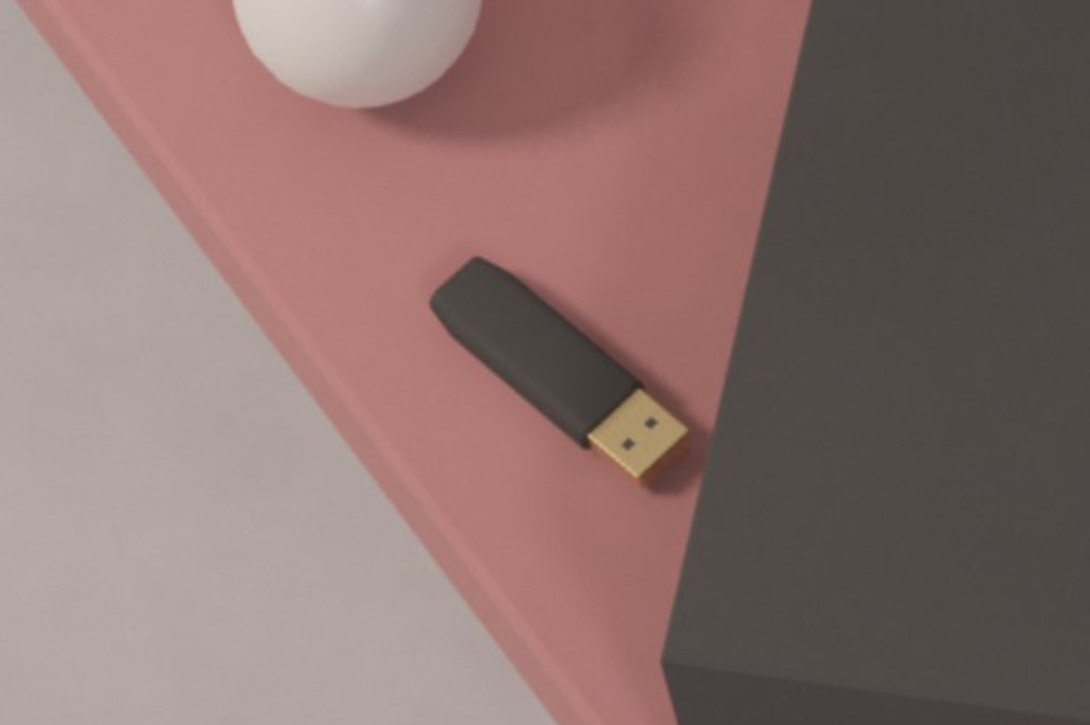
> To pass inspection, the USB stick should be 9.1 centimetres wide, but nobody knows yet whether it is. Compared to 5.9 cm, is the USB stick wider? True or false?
False.
